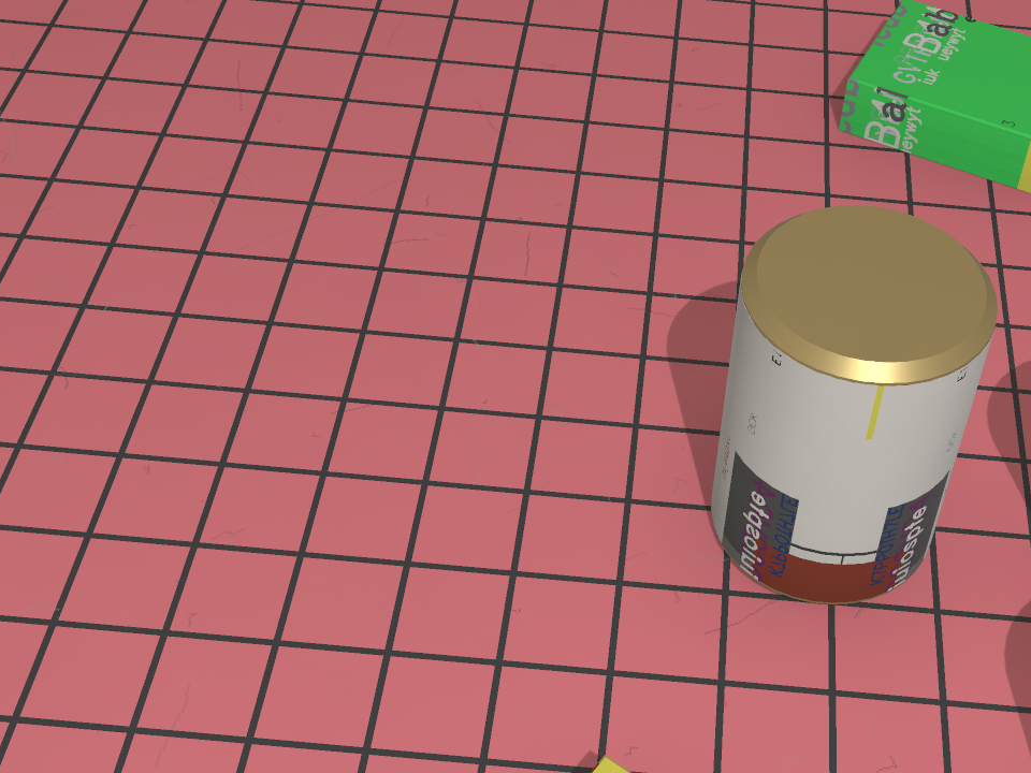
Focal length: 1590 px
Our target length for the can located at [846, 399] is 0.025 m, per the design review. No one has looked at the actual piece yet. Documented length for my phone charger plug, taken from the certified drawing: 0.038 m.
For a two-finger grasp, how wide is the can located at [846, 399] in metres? Width-wise, the can located at [846, 399] comes in at 0.071 m.
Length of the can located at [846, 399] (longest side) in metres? The longest visible dimension of the can located at [846, 399] is 0.126 m.
